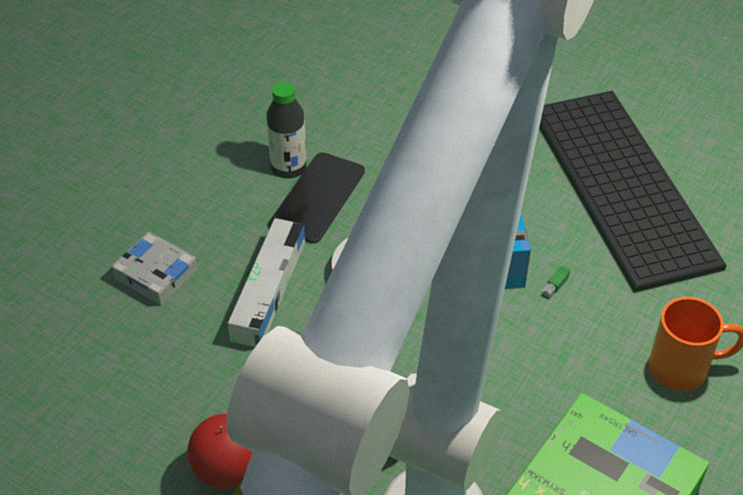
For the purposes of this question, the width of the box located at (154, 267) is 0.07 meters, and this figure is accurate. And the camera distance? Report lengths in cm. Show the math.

Physical size = 7.0 cm (as stated)
Opposite edges: (127, 252), (182, 283)
Size in the image = sqrt((182 - 127)^2 + (283 - 252)^2) = 63 px
Focal length: about 1250 px
Distance = focal length * physical size / size in the image = 1250 * 7.0 / 63 = 138.9 cm
